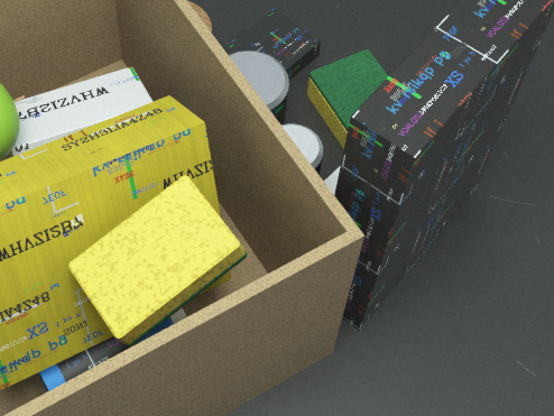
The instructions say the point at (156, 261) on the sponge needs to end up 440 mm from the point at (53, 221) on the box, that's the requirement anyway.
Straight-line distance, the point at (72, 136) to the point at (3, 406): 253 mm.
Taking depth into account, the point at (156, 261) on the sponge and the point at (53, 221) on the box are 84 mm apart.
